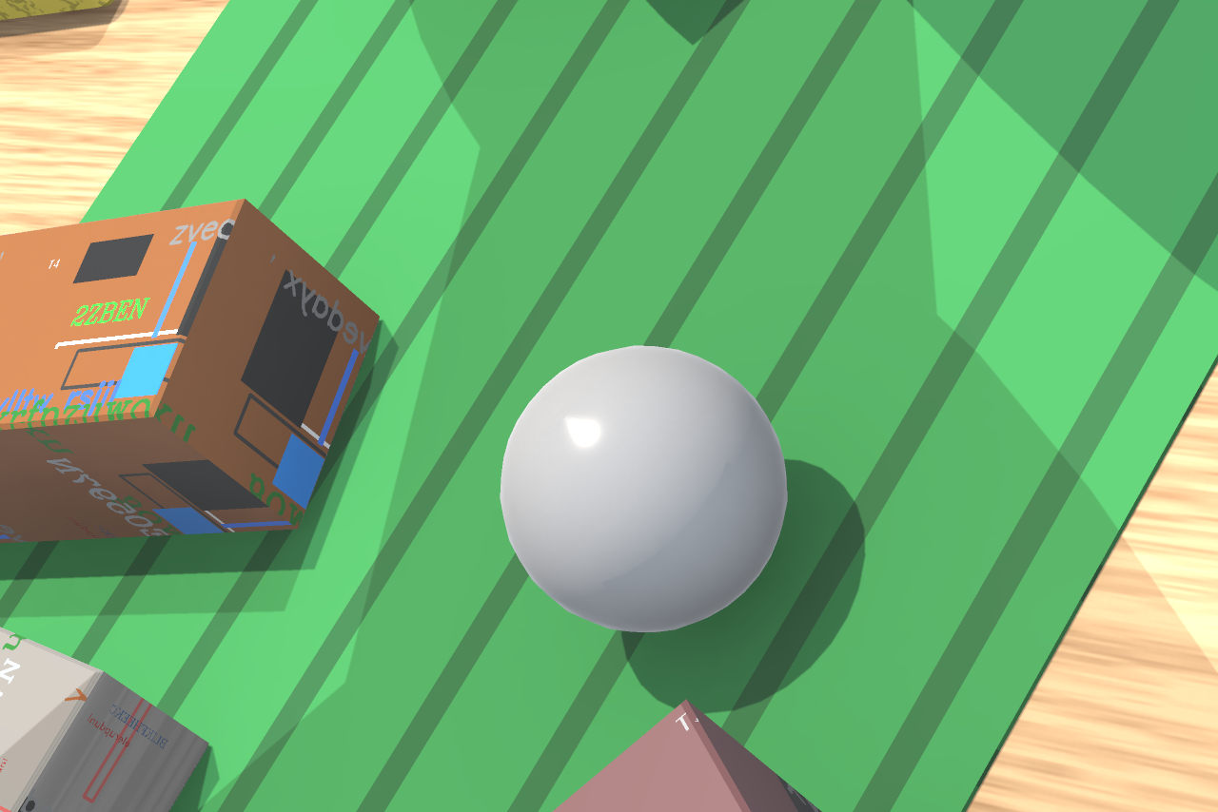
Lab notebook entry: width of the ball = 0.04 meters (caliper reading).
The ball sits 0.39 meters from the camera.
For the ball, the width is 0.04 meters.
